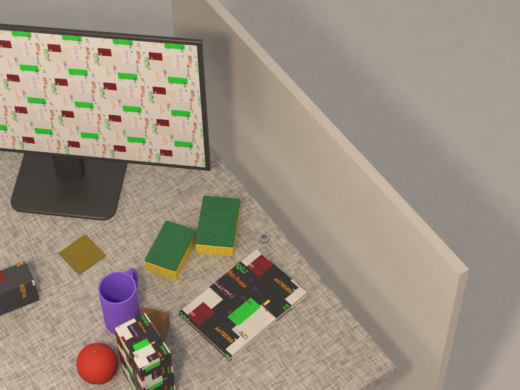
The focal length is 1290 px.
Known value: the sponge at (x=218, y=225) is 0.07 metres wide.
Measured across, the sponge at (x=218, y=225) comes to 0.07 metres.
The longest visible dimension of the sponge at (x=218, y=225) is 0.11 metres.
